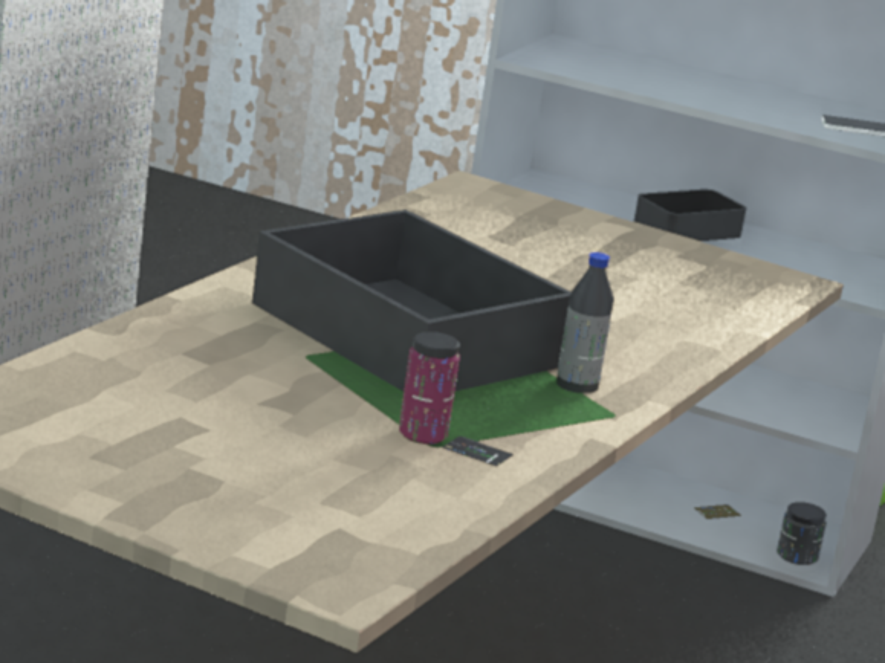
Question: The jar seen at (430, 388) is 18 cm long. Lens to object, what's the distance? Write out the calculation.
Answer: Physical size = 18.0 cm (your figure)
Opposite edges: (421, 443), (437, 333)
Size in pixels = sqrt((437 - 421)^2 + (443 - 333)^2) = 111 px
Focal length ≈ 2300 px
Depth = focal length * physical size / size in pixels = 2300 * 18.0 / 111 = 373.0 cm
